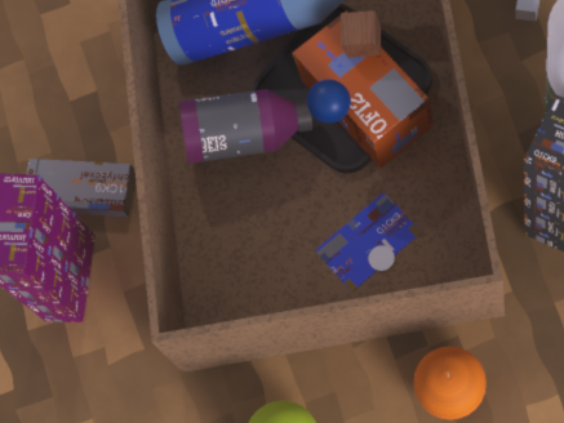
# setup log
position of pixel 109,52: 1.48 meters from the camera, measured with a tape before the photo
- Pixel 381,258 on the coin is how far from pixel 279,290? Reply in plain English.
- It comes to 0.1 meters.
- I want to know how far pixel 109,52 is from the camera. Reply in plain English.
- It's 1.48 meters away.
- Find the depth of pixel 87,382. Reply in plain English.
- That's 1.38 meters.
